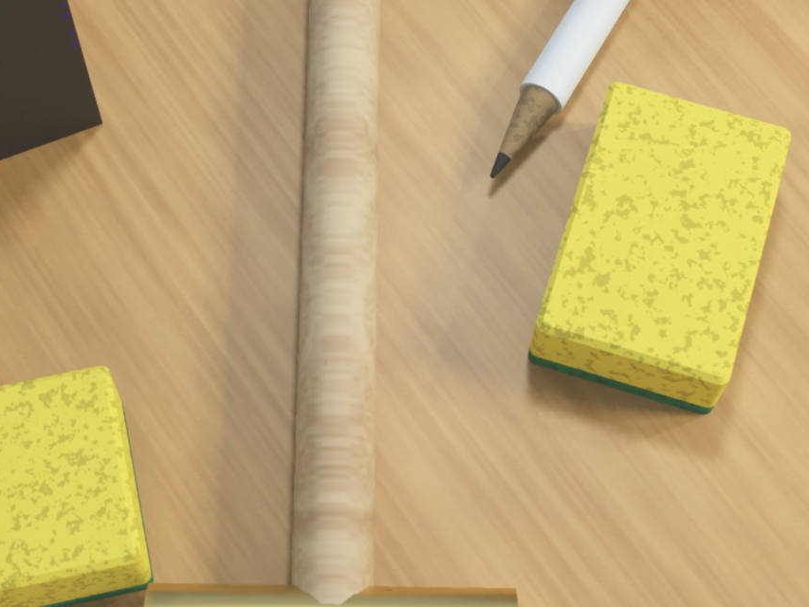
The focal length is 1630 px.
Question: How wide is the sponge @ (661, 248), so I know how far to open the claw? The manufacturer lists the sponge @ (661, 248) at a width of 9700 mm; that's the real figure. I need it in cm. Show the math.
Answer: 9700 mm can't be right, so I'll go by the picture.
Depth ≈ 52.1 cm
Opposite edges: (568, 218), (755, 275)
Apparent span = sqrt((755 - 568)^2 + (275 - 218)^2) = 195 px
Actual span = depth * apparent span / focal length = 52.1 * 195 / 1630 = 6.2 cm
